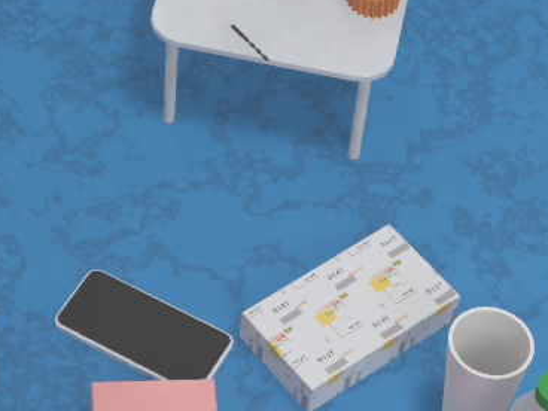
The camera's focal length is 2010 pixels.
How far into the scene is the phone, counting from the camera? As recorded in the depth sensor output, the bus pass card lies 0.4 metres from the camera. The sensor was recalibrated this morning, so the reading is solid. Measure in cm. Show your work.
True span ≈ 14.0 cm
Endpoints: (70, 296), (217, 369)
Span in the image = √((217 - 70)² + (369 - 296)²) = 164 px
Distance = focal length × true span / span in the image = 2010 × 14.0 / 164 = 171.6 cm
